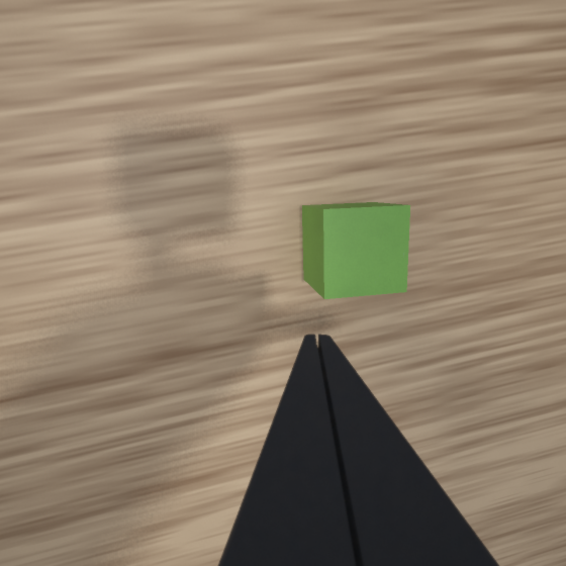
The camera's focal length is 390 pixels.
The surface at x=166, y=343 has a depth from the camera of 20 centimeters.
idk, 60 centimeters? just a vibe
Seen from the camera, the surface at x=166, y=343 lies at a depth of 20 centimeters.
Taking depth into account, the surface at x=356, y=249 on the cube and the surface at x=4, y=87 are 16 centimeters apart.
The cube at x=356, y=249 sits 16 centimeters from the camera.
